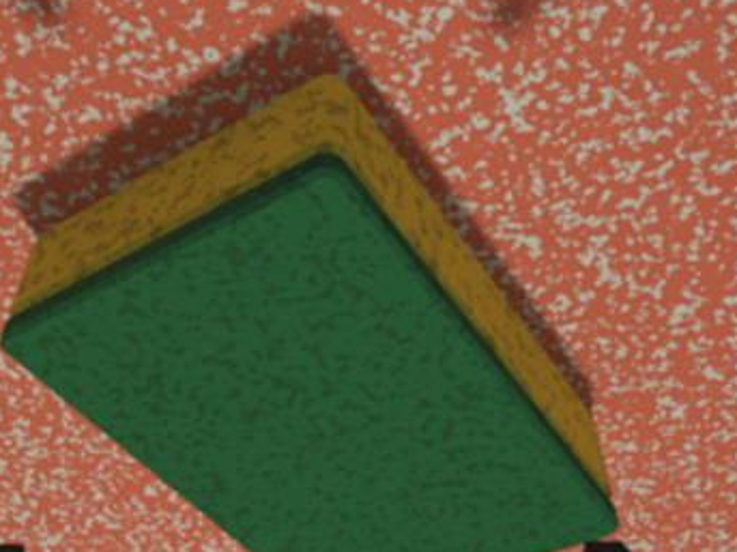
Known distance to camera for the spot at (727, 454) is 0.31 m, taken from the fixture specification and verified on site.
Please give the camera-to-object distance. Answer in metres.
0.31 metres
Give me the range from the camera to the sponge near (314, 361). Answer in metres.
0.224 metres
